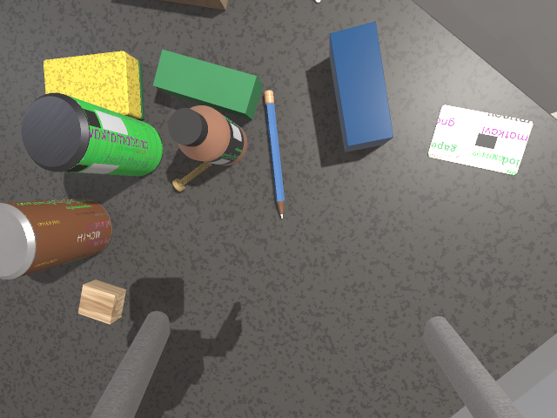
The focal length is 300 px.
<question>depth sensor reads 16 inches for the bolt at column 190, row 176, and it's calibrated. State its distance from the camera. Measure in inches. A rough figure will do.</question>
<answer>16 inches.</answer>
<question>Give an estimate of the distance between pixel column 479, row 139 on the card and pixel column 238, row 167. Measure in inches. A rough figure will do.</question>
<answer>12 inches.</answer>
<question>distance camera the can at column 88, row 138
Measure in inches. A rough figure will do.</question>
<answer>11 inches.</answer>
